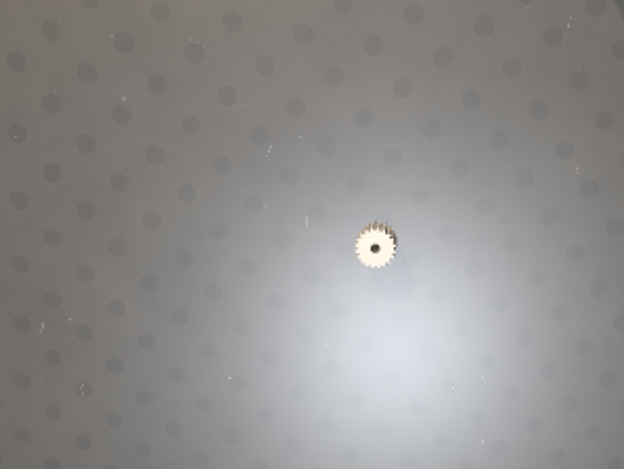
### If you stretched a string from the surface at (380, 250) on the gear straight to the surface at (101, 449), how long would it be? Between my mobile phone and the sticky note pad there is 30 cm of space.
Roughly 23.6 cm in a straight line.

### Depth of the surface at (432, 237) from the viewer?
Approximately 42.1 cm.

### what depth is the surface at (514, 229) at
Approximately 41.3 cm.

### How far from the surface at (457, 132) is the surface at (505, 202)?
Somewhere around 4.9 cm.

